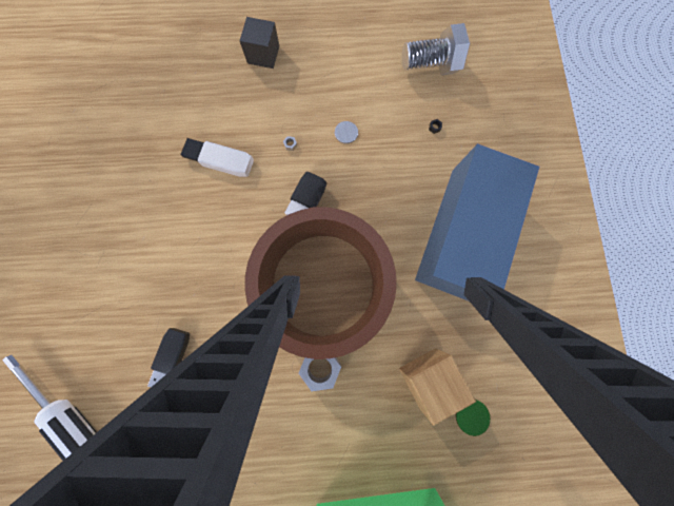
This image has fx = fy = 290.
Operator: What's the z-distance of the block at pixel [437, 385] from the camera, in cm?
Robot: 18.5 centimetres.
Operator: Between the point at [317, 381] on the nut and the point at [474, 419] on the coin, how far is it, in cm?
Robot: 11.6 centimetres.
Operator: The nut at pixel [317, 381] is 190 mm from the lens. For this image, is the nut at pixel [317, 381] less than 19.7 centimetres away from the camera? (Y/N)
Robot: Y.
